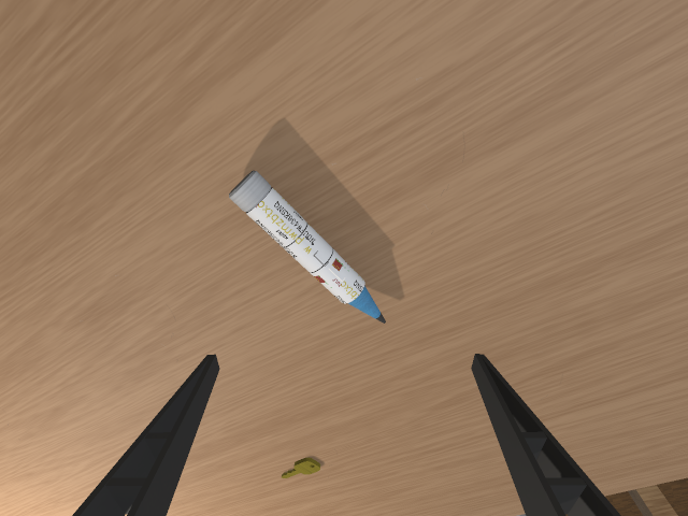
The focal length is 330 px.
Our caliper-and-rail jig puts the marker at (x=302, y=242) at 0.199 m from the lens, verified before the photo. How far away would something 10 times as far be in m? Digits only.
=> 1.99
